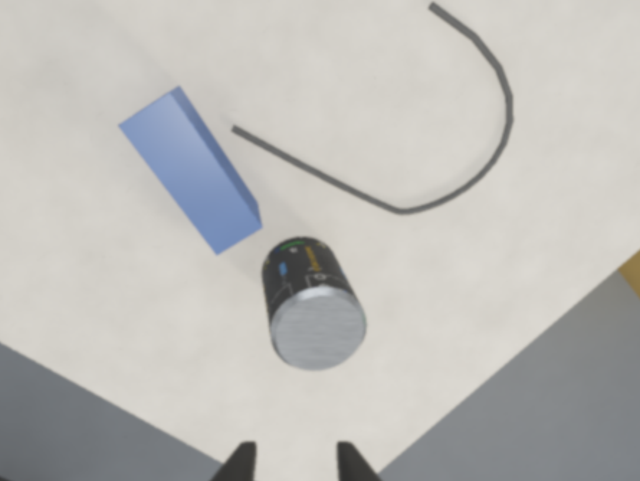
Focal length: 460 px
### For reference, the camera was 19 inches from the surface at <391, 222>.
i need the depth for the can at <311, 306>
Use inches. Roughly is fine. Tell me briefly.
The depth is 14 inches.

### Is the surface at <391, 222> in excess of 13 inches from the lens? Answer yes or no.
yes

